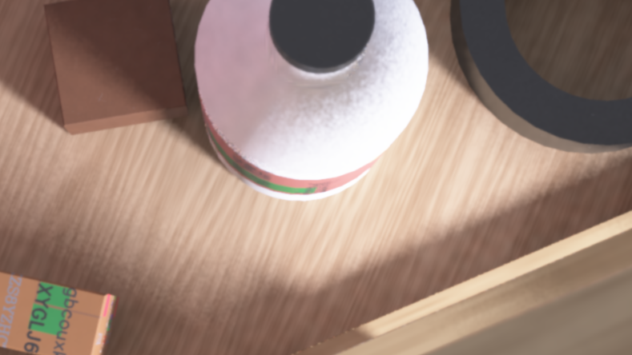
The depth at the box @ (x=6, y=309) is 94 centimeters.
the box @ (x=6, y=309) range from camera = 94 centimeters
